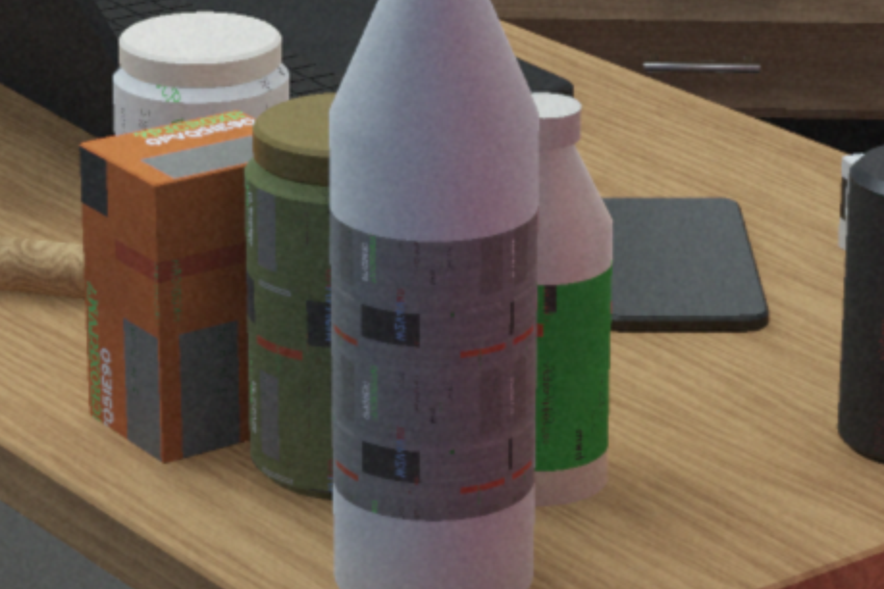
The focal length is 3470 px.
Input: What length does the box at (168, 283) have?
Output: approximately 0.14 metres
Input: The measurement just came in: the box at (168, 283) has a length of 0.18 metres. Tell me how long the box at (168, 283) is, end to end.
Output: 0.18 metres
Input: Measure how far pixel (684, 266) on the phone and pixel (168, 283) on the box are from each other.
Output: approximately 0.4 metres
